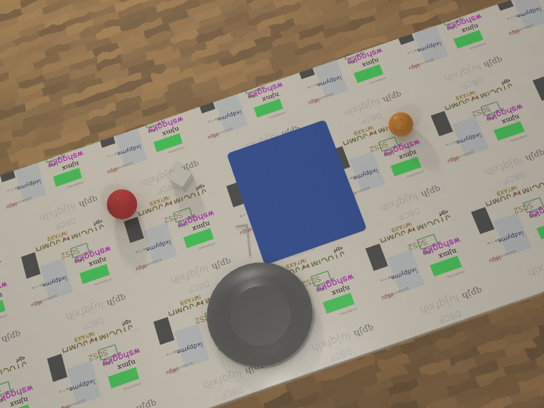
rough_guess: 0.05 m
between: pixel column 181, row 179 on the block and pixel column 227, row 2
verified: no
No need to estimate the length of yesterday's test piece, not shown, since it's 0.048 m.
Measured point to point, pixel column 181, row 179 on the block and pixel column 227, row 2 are 1.39 m apart.
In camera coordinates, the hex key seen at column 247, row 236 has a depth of 2.77 m.
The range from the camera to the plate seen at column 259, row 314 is 2.7 m.
